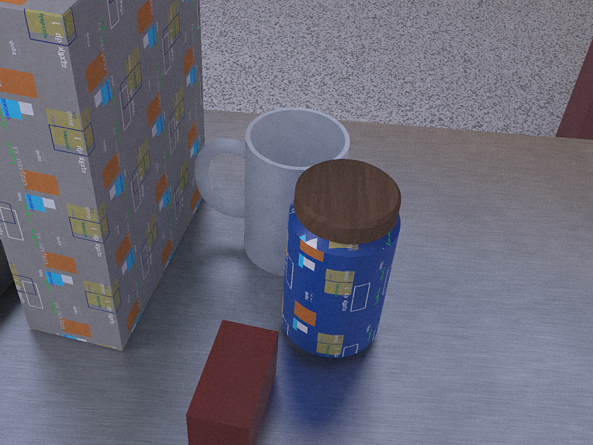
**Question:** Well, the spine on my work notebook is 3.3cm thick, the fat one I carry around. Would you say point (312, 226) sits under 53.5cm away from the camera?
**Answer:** yes

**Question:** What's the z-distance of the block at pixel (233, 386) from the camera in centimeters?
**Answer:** 37.8cm

